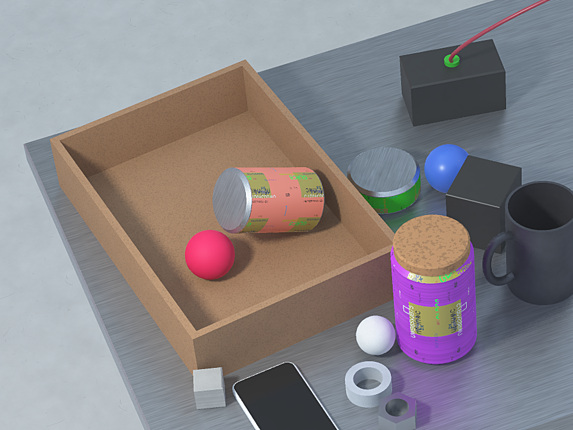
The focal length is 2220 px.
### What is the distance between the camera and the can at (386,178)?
about 8.4 ft

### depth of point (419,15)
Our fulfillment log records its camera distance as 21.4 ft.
21.4 ft

